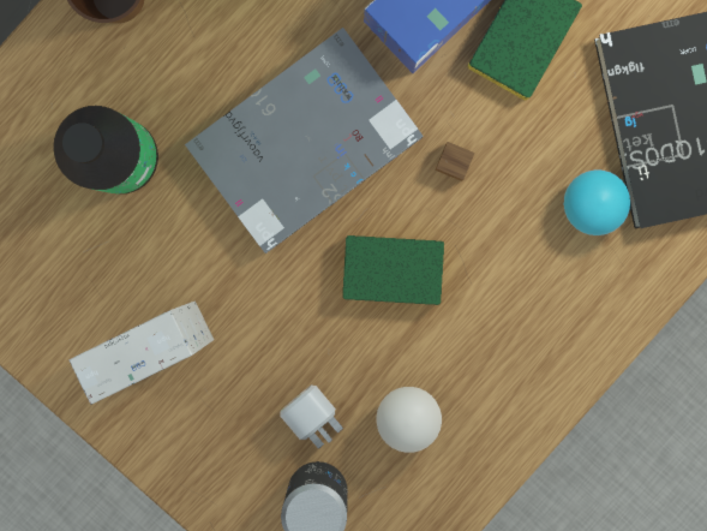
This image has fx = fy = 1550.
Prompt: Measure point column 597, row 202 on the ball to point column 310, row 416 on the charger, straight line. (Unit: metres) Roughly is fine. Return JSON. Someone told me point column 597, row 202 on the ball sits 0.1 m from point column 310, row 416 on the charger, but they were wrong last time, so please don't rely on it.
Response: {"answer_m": 0.3}

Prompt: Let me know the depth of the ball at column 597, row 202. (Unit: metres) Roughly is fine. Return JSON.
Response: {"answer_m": 1.3}

